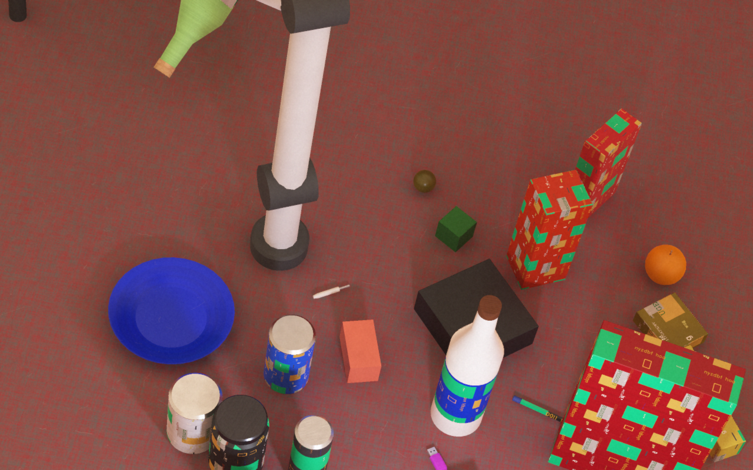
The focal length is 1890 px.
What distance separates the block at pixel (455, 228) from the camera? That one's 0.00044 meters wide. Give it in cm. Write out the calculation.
0.00044 meters can't be right, so I'll go by the picture.
True size: about 5.4 cm
Edges: (442, 218), (469, 239)
Apparent size = sqrt((469 - 442)^2 + (239 - 218)^2) = 34 px
Distance from the camera = focal length * true size / apparent size = 1890 * 5.4 / 34 = 300.2 cm
